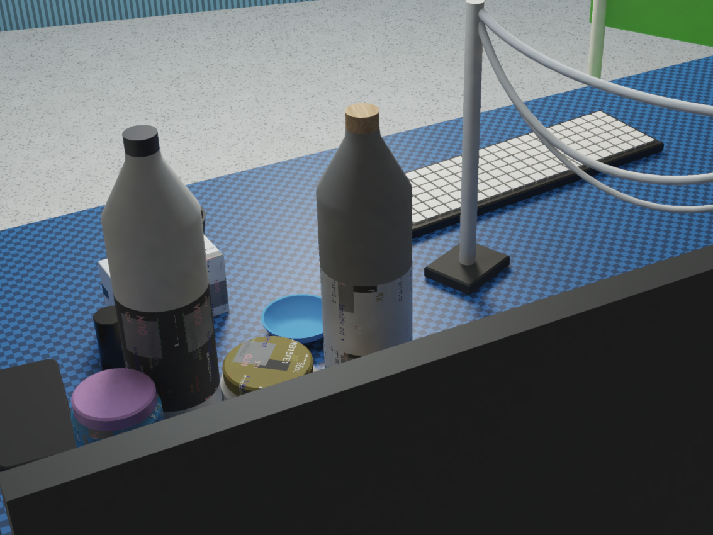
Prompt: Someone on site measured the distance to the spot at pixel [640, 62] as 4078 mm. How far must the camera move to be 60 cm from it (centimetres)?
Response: 347.8 cm

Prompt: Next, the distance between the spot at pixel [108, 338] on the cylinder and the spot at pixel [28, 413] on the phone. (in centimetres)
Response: 11.6 cm

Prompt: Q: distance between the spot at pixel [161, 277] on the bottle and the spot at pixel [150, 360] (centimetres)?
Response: 9.9 cm

